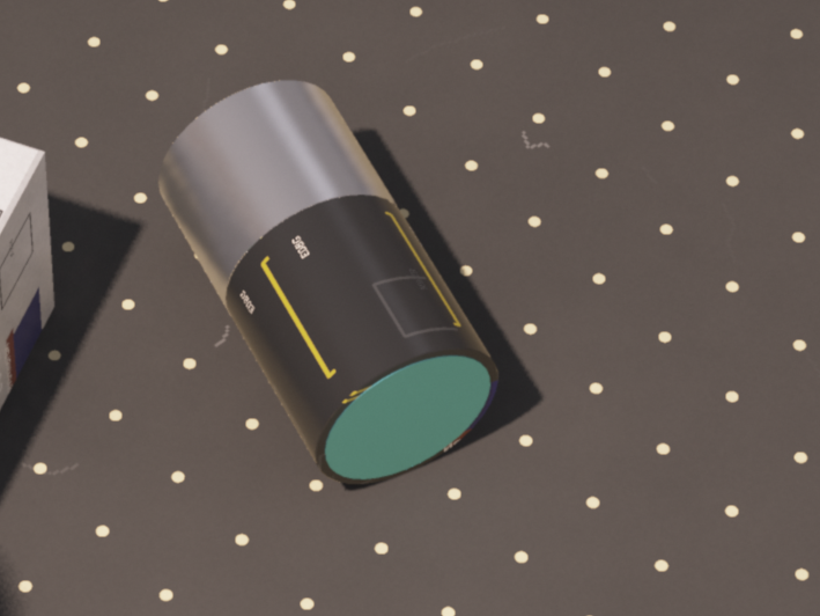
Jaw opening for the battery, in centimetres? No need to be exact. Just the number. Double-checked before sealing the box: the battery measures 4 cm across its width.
4
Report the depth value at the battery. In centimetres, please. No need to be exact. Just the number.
81
